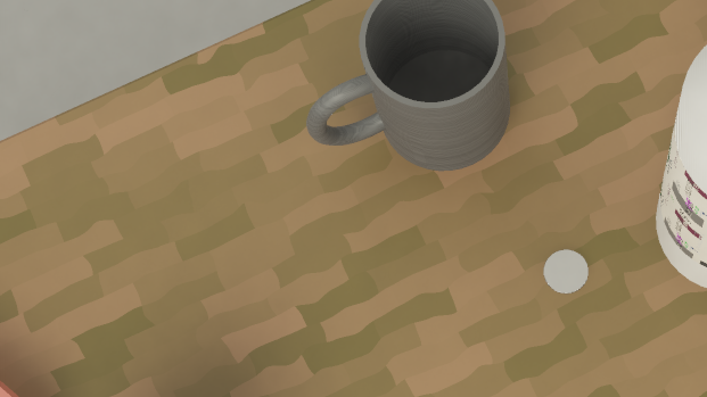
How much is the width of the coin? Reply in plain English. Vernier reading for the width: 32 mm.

32 mm

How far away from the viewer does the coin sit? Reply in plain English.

1245 mm from the camera.

